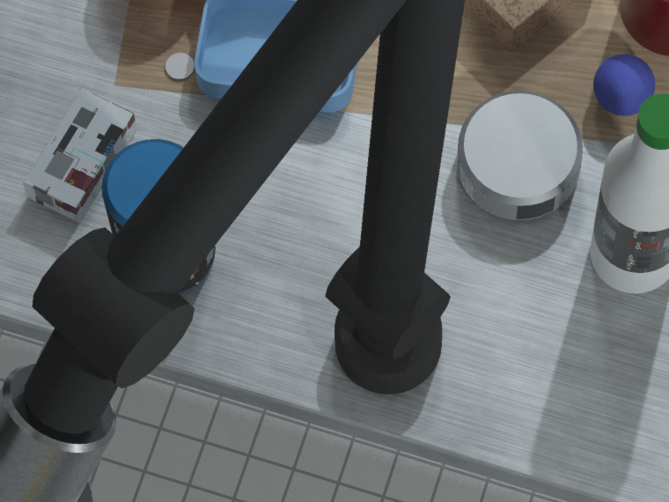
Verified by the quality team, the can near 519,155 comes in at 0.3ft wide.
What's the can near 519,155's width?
0.3ft wide.

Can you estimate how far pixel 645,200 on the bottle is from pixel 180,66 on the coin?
1.4ft

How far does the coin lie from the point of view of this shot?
7ft from the camera.

